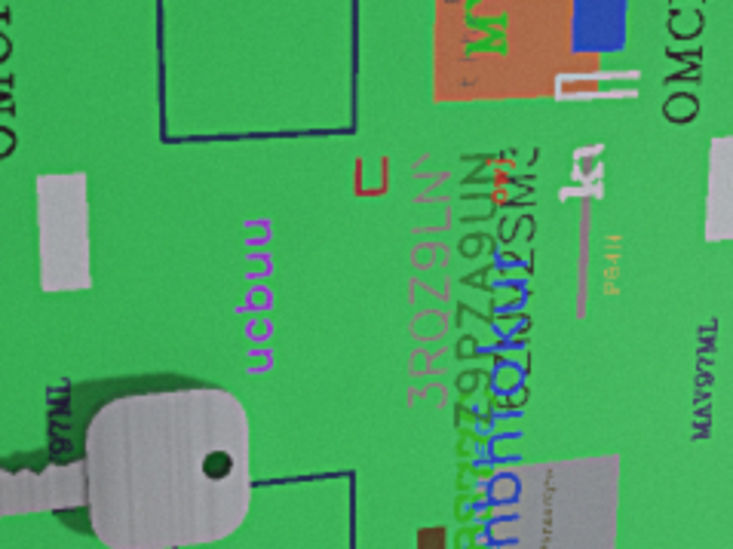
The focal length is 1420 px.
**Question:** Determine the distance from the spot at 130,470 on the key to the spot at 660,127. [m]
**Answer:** approximately 0.084 meters

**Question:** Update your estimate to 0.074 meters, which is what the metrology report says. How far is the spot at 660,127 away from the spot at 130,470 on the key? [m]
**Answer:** 0.074 meters

